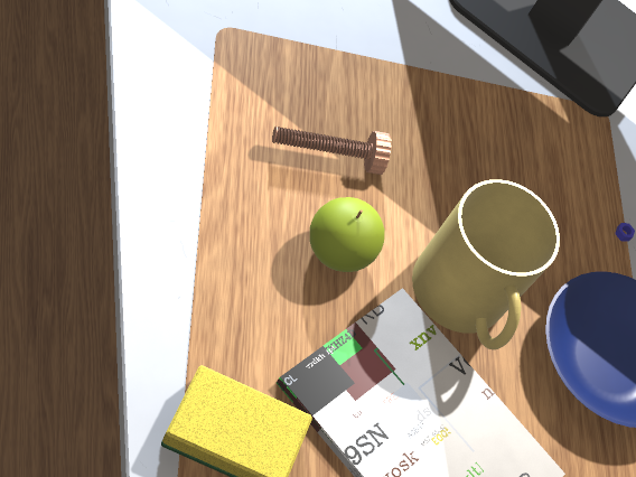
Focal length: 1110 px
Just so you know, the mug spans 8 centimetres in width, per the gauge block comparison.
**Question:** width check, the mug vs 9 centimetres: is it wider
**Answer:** no

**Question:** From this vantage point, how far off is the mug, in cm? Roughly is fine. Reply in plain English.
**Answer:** 87 centimetres from the camera.

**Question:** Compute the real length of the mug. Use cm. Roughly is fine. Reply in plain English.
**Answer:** It's 12 centimetres long.

